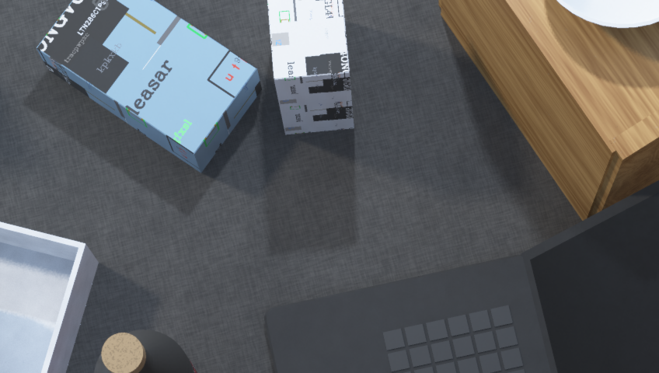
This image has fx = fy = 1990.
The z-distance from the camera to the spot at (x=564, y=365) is 5.5 ft.
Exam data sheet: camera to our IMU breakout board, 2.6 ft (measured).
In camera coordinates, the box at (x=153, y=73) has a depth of 5.7 ft.
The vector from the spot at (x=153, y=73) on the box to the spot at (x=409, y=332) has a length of 1 ft.
